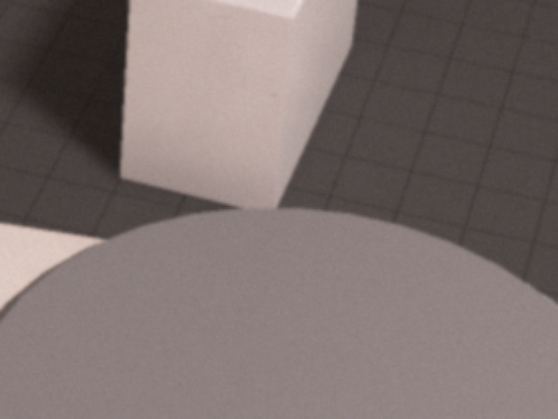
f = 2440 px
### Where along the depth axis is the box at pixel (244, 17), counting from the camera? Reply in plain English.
Looks like 47.1 cm.

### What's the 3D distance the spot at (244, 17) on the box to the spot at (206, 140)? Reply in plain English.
I'd say 3.2 cm.

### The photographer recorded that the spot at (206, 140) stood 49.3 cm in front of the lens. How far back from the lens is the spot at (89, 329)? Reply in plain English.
The camera is 24.9 cm from the spot at (89, 329).

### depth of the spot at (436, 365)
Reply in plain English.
25 cm from the camera.

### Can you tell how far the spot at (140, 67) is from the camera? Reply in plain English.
The camera is 48.6 cm from the spot at (140, 67).

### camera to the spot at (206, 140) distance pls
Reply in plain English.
The camera is 49.3 cm from the spot at (206, 140).

